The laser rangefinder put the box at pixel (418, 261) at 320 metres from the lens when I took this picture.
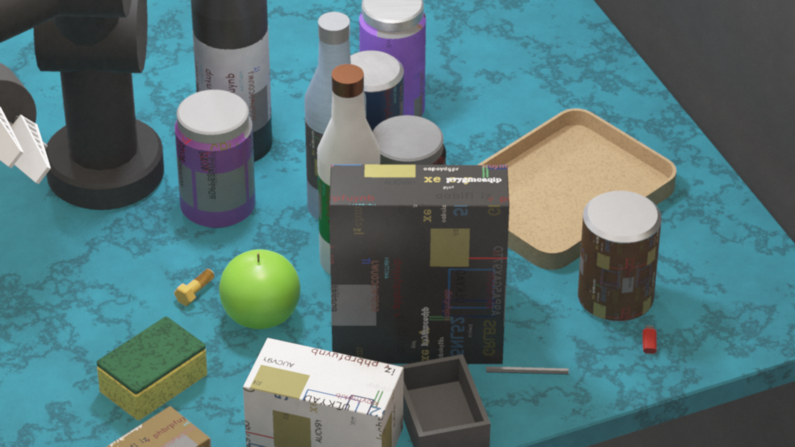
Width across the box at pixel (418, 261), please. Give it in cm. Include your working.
320 metres can't be right, so I'll go by the picture.
Distance from the camera ≈ 228.7 cm
Edges: (330, 263), (506, 264)
Size in the image = √((506 - 330)² + (264 - 263)²) = 176 px
Focal length ≈ 2510 px
Actual size = distance from the camera · size in the image / focal length = 228.7 · 176 / 2510 = 16.0 cm
